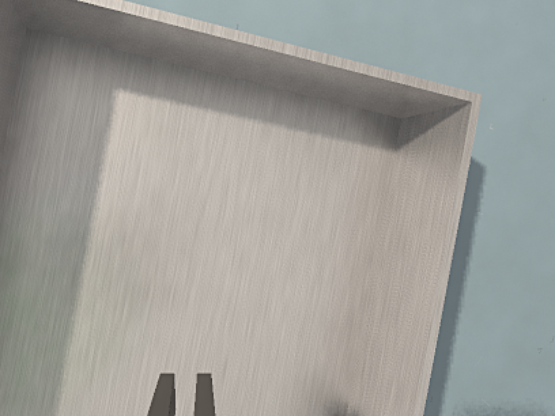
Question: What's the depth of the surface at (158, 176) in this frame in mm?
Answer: approx. 264 mm

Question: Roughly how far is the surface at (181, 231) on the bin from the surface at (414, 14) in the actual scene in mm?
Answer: approx. 201 mm

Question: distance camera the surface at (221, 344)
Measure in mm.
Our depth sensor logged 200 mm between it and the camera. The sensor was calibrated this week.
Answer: 200 mm

